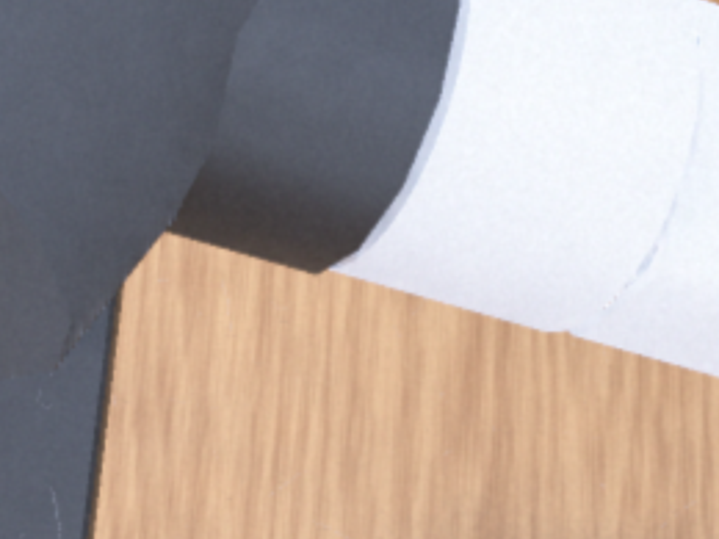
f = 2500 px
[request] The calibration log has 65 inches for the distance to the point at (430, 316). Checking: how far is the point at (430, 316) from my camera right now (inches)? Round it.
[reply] 65
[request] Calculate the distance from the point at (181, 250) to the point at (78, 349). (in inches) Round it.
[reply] 31
